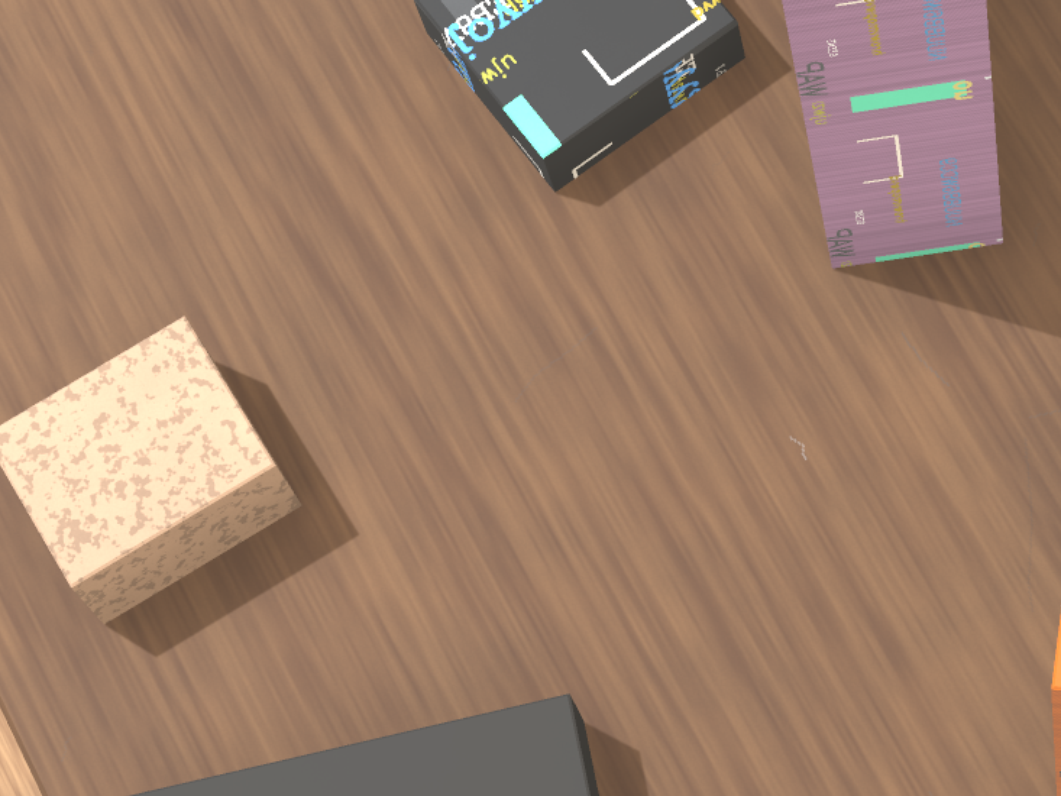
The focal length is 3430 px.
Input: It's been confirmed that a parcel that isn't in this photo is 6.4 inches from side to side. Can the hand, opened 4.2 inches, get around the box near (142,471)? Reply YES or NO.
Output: YES
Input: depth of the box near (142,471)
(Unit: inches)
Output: 42.6 inches.
